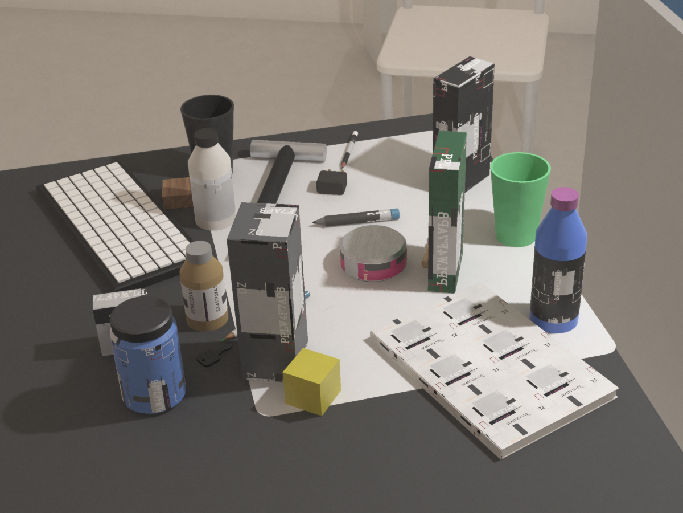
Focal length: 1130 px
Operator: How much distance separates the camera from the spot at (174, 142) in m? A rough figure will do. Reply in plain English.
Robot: Its depth is about 3.7 metres.
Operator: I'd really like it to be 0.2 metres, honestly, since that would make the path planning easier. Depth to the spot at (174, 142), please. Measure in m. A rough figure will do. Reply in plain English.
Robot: About 3.7 metres.
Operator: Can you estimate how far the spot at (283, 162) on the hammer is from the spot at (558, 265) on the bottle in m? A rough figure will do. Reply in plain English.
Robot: Around 0.5 metres, point to point.
